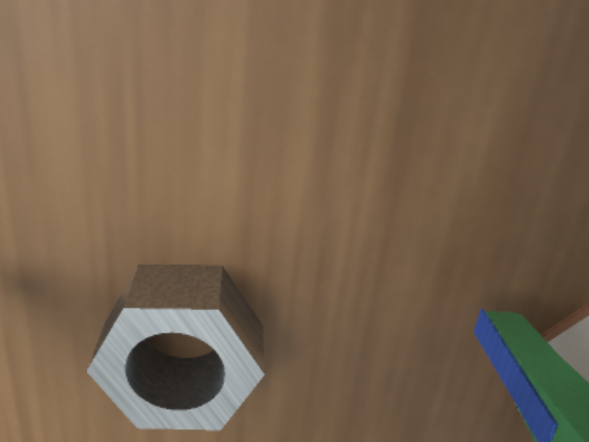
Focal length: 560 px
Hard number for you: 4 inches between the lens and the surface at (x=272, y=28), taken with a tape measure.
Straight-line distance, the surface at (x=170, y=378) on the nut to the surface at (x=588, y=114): 4 inches.
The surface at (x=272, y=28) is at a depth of 4 inches.
